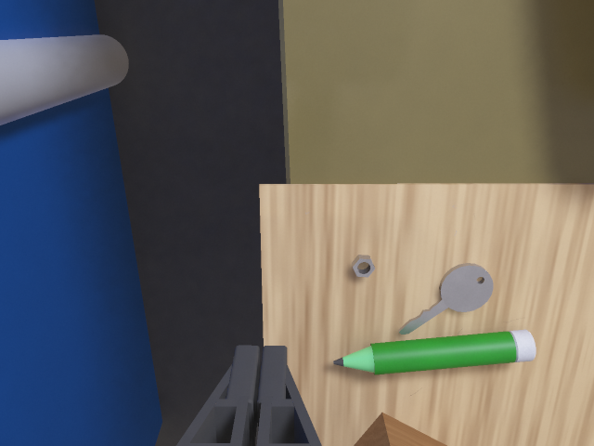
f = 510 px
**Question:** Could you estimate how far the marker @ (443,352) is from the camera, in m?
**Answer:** 0.257

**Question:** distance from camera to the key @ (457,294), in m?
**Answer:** 0.258

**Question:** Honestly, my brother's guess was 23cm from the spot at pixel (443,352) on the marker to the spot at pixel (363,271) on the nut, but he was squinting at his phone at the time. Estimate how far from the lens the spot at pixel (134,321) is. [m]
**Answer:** 1.041

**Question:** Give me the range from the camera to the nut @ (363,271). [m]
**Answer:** 0.253

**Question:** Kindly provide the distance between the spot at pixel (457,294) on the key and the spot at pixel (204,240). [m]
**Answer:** 0.843

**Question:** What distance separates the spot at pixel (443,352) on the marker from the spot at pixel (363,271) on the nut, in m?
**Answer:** 0.058

